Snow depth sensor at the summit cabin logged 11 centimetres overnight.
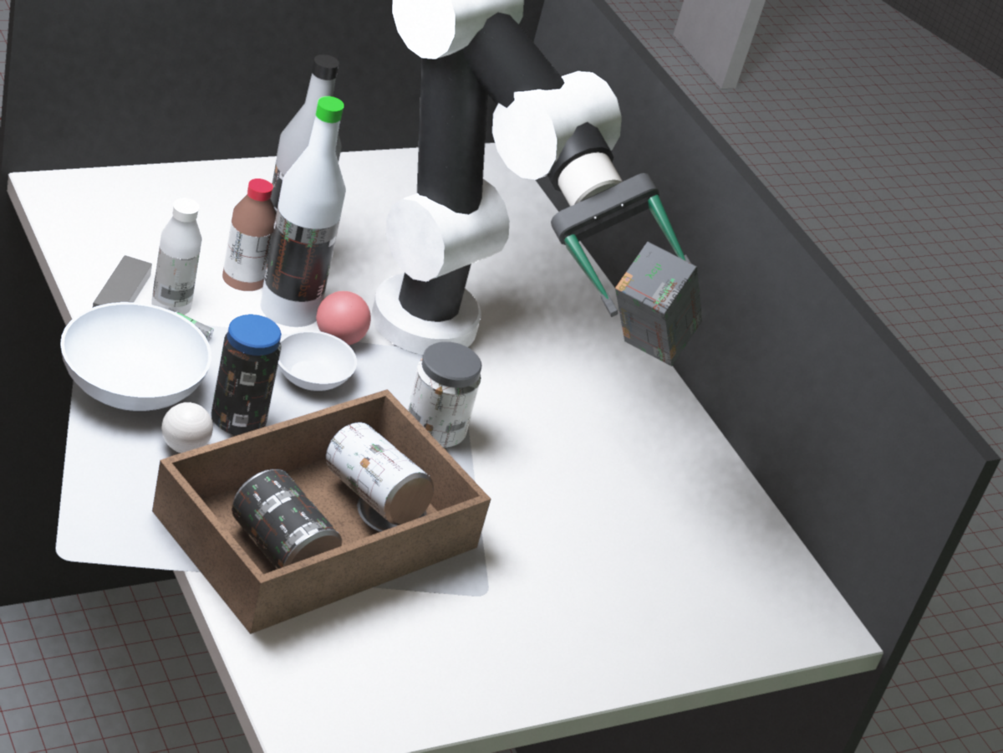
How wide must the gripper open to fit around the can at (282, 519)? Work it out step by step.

Distance ~ 212.4 cm
Opposite edges: (257, 544), (309, 500)
Size in pixels = sqrt((309 - 257)**2 + (544 - 500)**2) = 68 px
Focal length ~ 2010 px
True size = distance * size in pixels / focal length = 212.4 * 68 / 2010 = 7.2 cm
